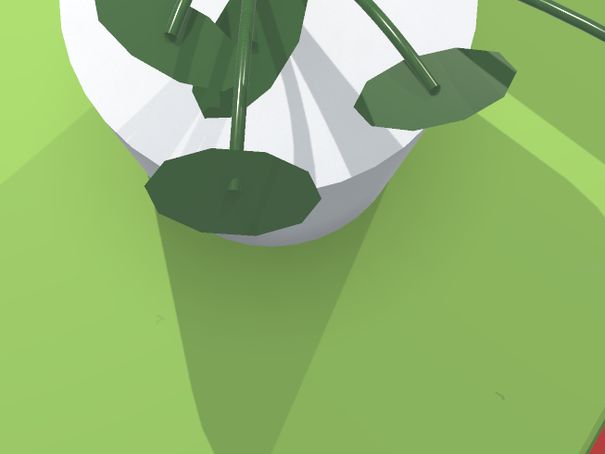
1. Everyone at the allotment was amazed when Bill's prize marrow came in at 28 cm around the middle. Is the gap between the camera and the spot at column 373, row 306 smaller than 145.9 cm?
yes
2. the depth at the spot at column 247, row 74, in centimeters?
91.9 cm
